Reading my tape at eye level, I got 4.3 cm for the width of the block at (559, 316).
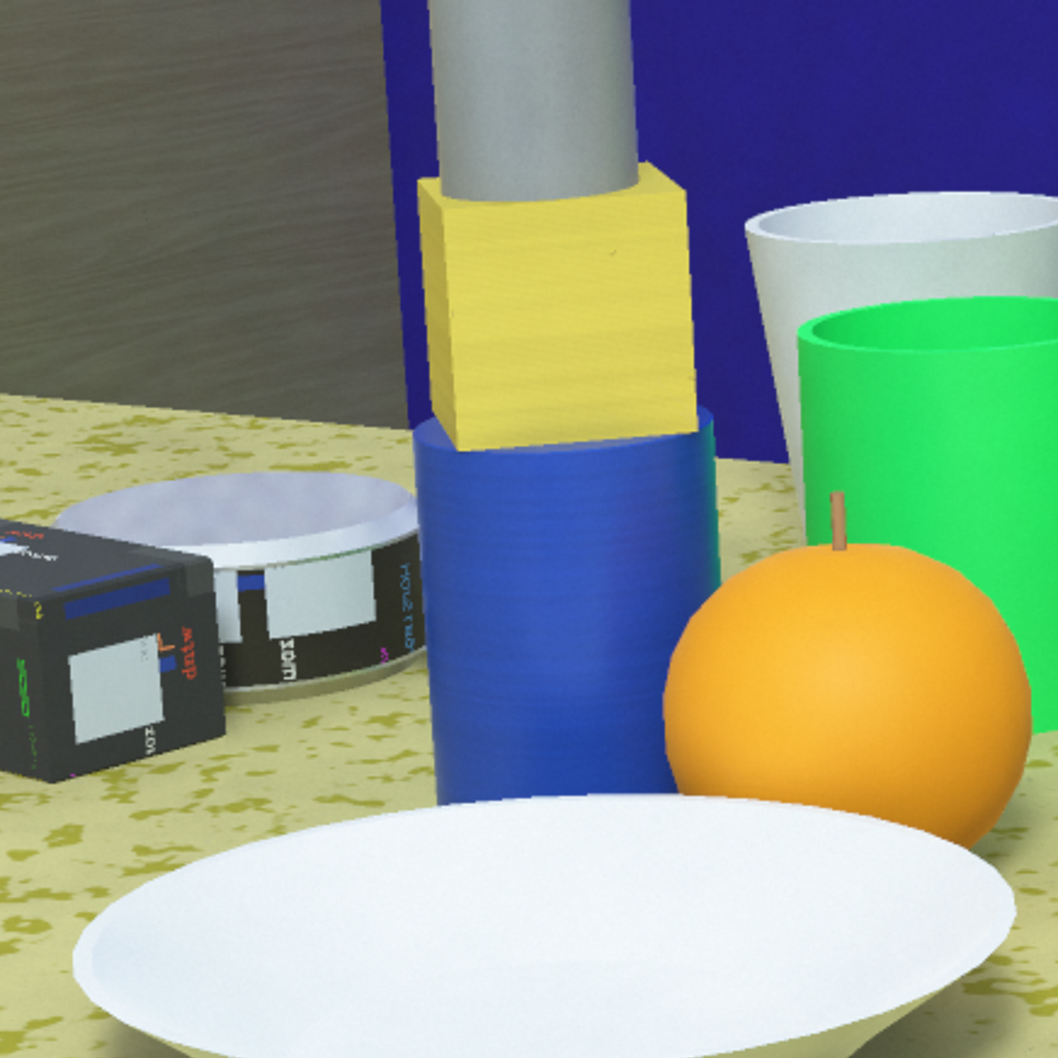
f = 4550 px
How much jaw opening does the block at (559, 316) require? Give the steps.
True size = 4.3 cm, as given
Answer: 4.3 cm
